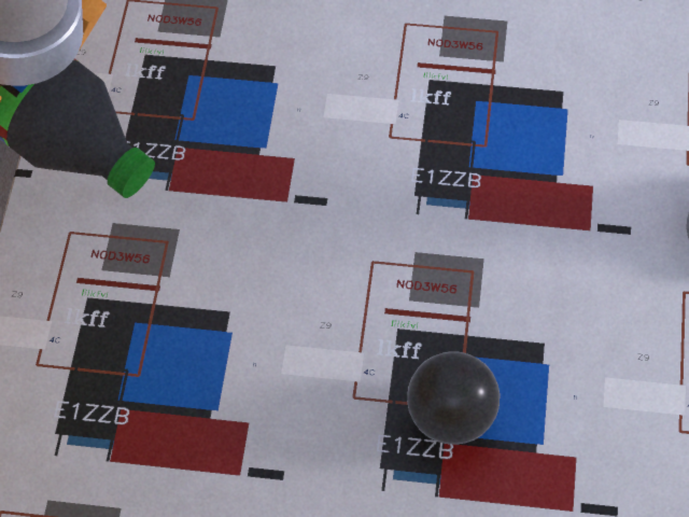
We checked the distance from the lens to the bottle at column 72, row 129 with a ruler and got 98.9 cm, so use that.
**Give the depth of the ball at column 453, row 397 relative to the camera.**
112.4 cm

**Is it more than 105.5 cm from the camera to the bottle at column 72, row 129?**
No

